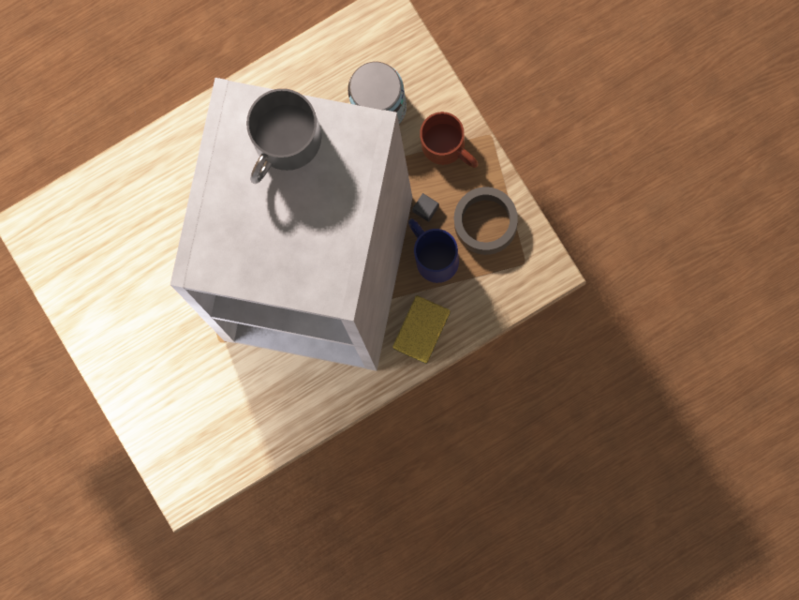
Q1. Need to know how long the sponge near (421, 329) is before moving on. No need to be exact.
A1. Around 0.1 metres

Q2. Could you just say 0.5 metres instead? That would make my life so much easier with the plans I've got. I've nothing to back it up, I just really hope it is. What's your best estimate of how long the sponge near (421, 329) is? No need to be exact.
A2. Around 0.1 metres

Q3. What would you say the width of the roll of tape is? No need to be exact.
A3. Around 0.1 metres

